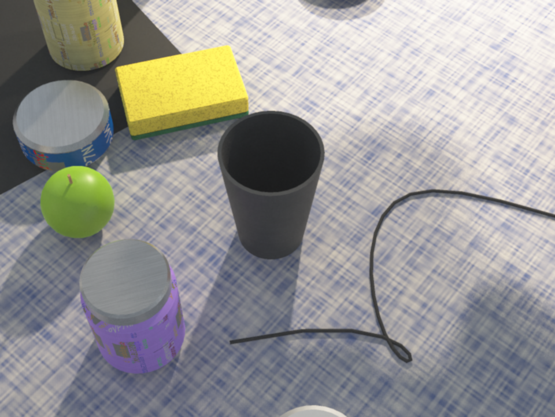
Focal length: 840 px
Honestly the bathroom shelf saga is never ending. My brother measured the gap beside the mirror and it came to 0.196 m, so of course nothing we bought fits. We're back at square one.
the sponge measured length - 0.111 m
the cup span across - 0.074 m
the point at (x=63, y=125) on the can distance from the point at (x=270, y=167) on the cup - 0.191 m
